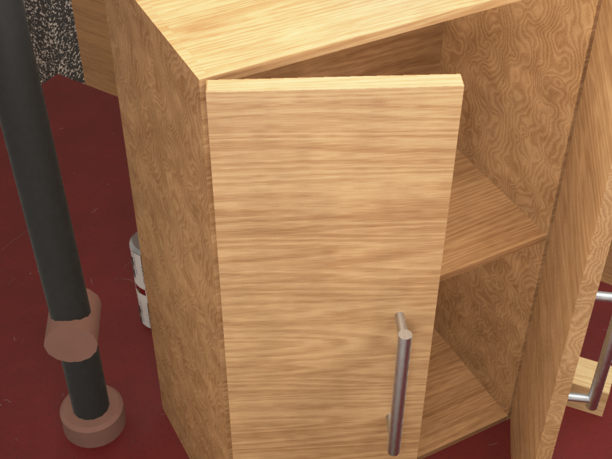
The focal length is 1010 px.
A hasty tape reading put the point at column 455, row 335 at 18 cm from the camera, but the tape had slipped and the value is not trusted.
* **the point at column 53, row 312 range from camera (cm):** 101.7
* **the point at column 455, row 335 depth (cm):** 122.1
